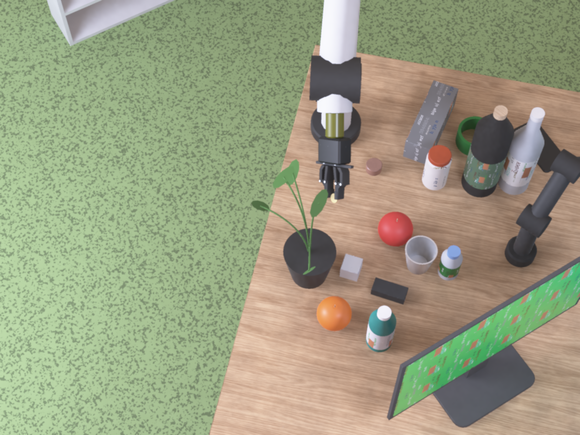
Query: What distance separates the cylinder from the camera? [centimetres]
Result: 256
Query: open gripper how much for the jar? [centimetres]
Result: 6
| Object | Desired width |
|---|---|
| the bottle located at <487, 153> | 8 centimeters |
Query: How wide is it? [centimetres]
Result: 9
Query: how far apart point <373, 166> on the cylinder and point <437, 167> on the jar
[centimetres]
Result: 17
